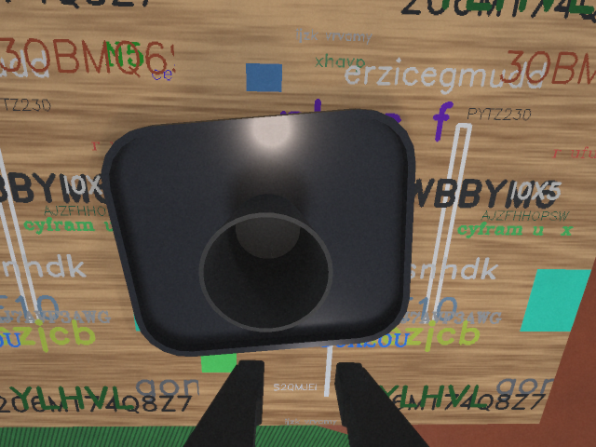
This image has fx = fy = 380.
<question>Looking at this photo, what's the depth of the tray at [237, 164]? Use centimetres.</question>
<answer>31.1 cm.</answer>
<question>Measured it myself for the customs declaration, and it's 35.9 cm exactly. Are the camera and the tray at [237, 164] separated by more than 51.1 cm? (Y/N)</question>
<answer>N.</answer>
